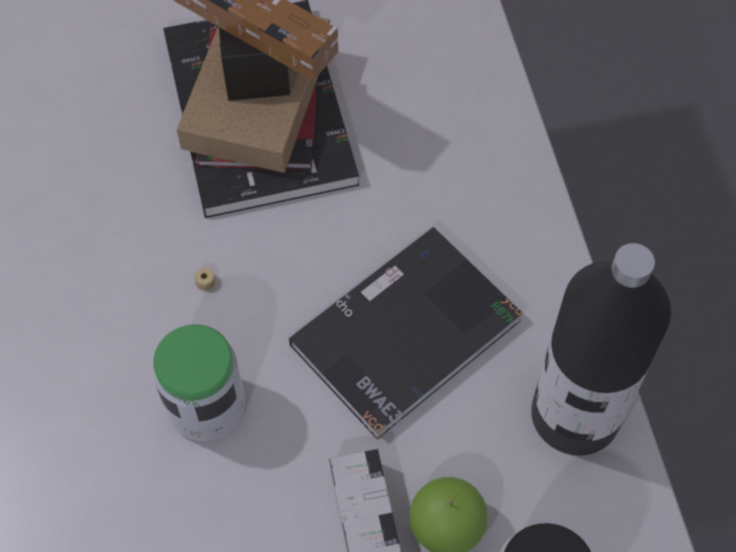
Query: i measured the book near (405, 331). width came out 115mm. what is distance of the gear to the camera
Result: 1099mm from the camera.
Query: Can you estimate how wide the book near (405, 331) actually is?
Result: 115mm wide.
